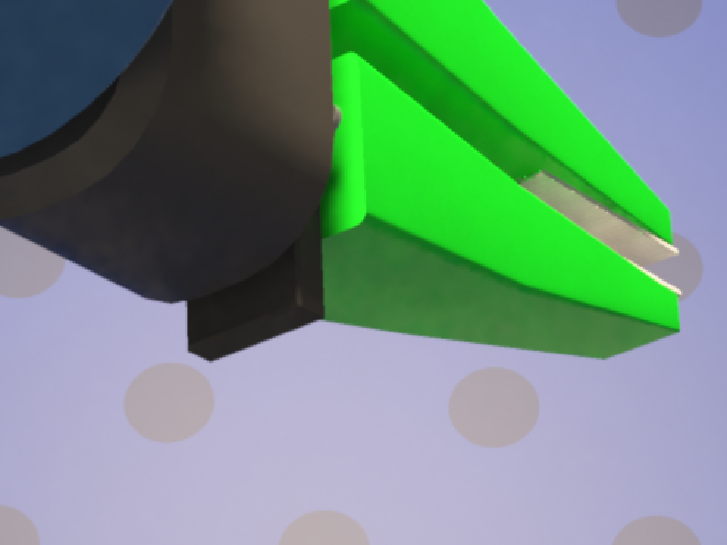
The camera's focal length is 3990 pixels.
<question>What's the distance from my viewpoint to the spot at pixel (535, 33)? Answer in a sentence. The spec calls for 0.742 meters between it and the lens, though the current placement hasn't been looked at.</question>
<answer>Relative to the camera, the spot at pixel (535, 33) sits at a depth of 0.95 meters.</answer>
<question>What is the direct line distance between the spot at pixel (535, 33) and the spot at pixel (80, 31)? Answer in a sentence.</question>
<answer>The direct distance between the spot at pixel (535, 33) and the spot at pixel (80, 31) works out to 0.452 meters.</answer>
